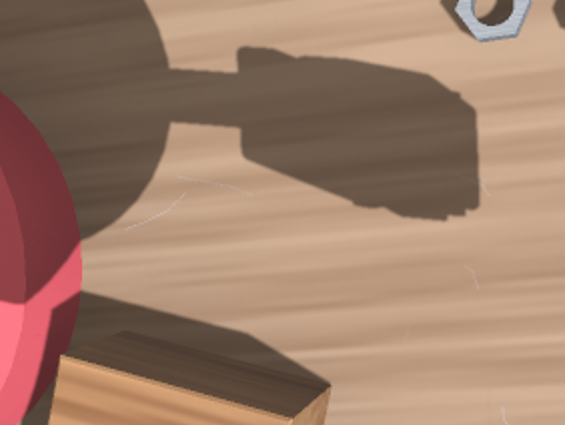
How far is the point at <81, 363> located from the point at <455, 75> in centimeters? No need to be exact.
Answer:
Approx. 9 cm
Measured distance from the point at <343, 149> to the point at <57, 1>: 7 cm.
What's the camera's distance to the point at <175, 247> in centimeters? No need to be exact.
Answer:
Approx. 22 cm
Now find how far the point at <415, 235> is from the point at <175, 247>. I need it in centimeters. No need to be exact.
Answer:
Approx. 5 cm
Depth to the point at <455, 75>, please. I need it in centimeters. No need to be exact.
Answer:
Approx. 20 cm
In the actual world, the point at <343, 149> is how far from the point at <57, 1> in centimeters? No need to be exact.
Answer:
7 cm
